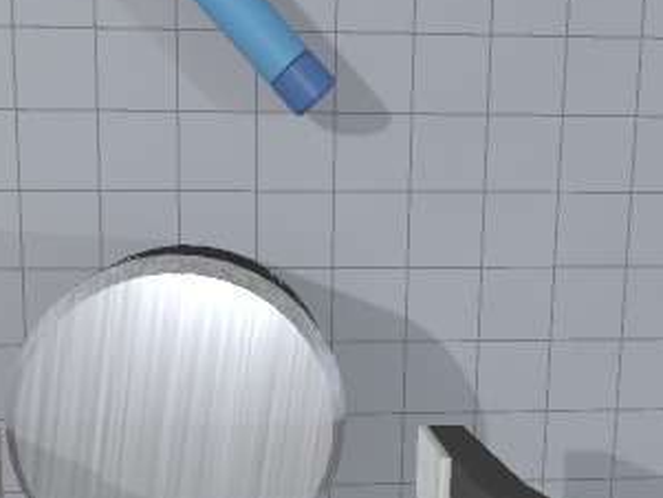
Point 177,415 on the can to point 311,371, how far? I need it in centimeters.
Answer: about 3.4 centimetres
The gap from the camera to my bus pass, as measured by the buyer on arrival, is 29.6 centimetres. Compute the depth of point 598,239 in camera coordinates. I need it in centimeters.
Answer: about 18.3 centimetres
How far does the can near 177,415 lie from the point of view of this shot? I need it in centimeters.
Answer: about 13.2 centimetres
